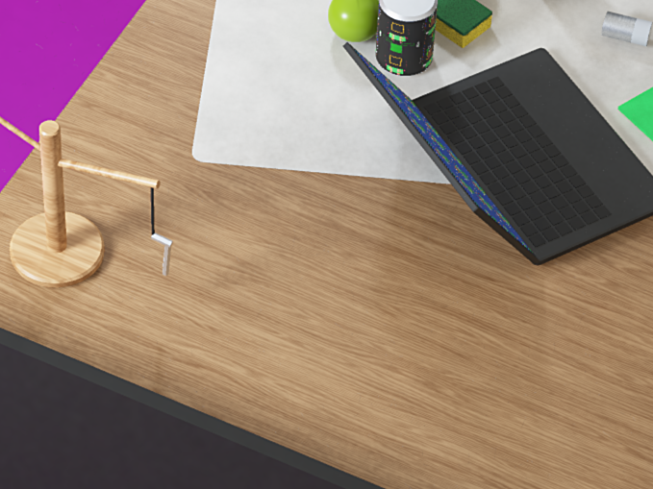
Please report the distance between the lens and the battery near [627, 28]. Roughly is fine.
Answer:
12 ft
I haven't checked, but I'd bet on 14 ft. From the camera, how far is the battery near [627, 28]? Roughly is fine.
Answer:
12 ft
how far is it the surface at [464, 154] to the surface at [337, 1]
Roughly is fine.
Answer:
1 ft
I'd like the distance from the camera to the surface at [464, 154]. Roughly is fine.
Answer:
12 ft
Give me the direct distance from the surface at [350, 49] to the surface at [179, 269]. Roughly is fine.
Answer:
1 ft
